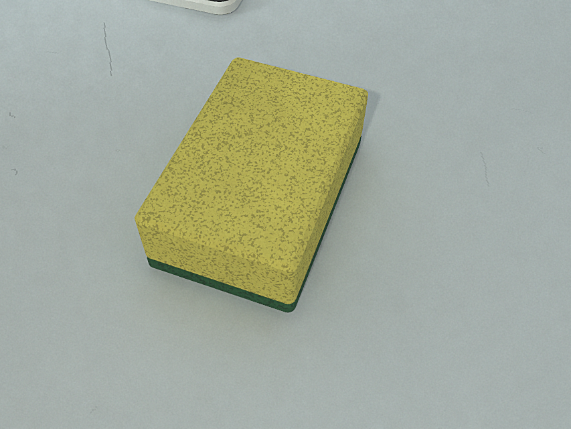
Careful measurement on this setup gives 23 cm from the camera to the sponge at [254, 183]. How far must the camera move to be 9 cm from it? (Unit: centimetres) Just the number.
14
